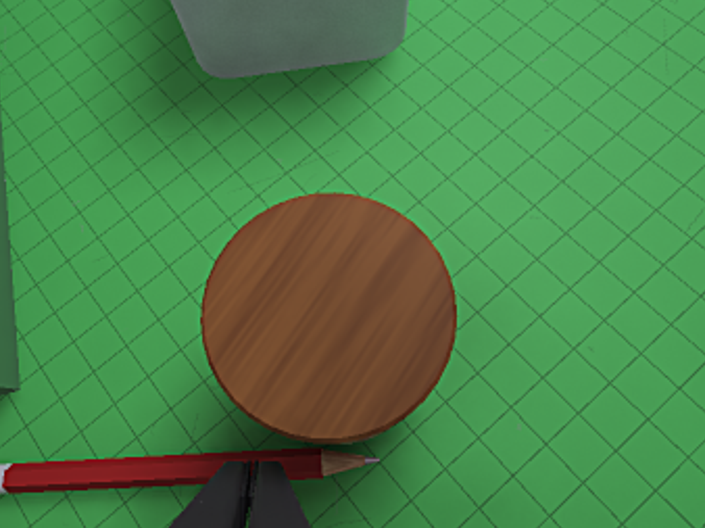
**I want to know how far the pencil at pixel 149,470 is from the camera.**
I'd say 6.2 inches.

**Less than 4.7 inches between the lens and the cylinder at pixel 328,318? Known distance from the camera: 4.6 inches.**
yes

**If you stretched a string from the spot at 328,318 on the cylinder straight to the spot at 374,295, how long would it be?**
It comes to 0.5 inches.

